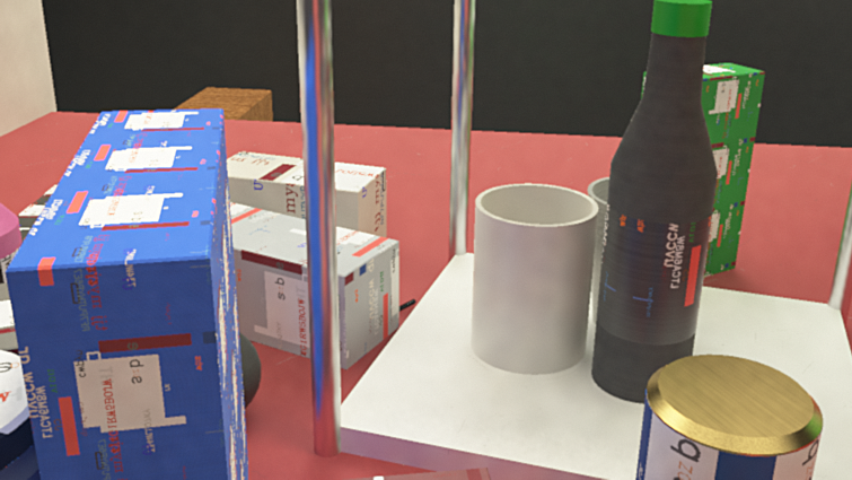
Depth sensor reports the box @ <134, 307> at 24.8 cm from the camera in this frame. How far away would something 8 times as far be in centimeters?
Going by the figure you gave, it's 198.4 cm.
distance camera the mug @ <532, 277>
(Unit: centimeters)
51.5 cm from the camera.
